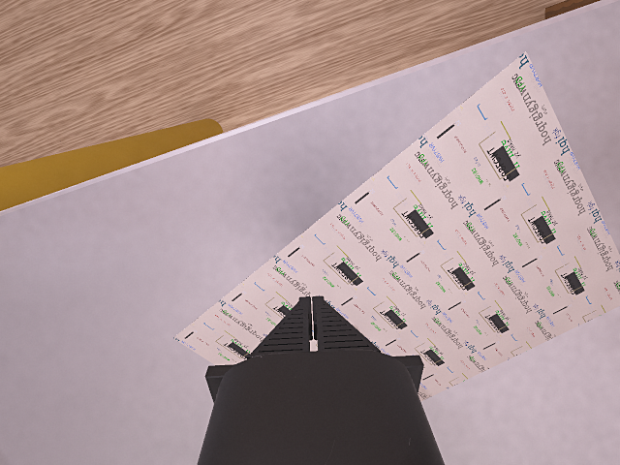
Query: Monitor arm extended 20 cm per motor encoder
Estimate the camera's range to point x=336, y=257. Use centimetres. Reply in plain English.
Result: Measured from the camera, point x=336, y=257 is 19.2 cm away.
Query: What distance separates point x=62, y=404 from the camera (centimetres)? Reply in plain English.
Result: The camera sees point x=62, y=404 at a depth of 26.6 cm.
